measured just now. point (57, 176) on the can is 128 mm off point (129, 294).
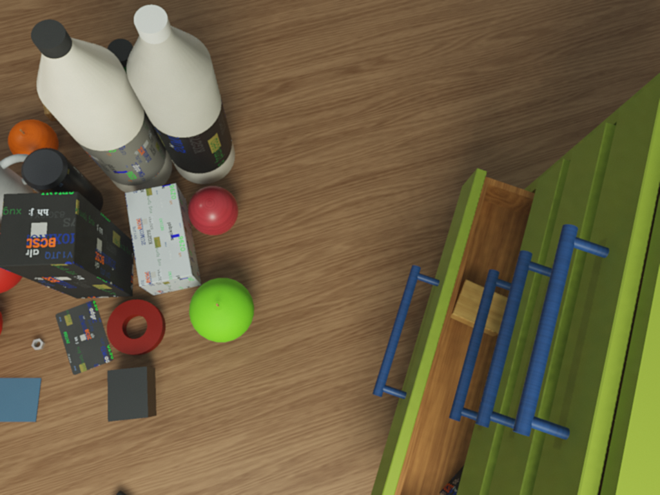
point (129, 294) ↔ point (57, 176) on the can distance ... 128 mm.
